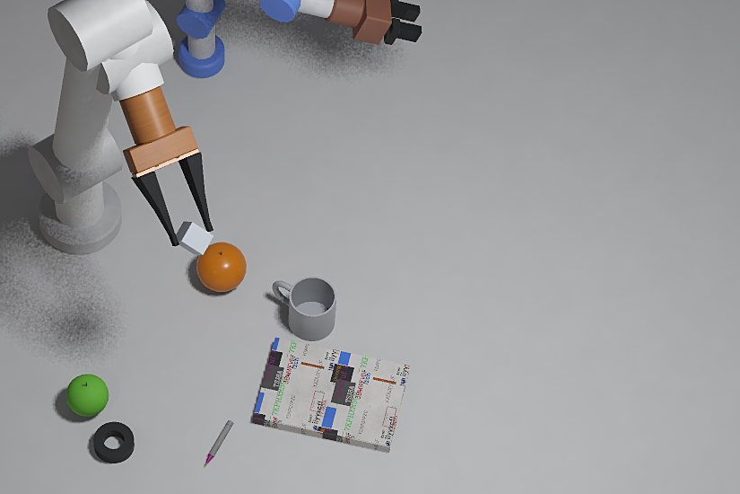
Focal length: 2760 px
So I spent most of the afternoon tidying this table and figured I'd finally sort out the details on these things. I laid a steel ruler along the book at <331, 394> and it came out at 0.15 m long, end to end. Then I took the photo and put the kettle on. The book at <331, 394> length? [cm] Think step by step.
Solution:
True size = 15.0 cm (as stated)
No estimate is needed, so the answer is 15.0 cm.
